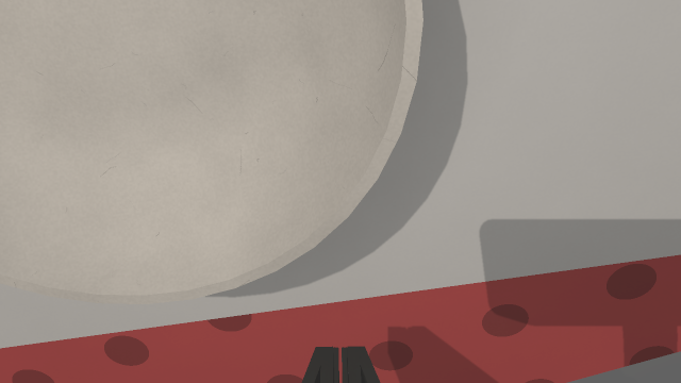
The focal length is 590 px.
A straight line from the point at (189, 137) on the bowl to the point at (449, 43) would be 0.068 m long.
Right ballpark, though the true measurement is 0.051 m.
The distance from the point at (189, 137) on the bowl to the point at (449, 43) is 0.051 m.
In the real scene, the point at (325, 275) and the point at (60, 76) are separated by 0.068 m, point to point.
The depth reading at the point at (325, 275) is 0.136 m.
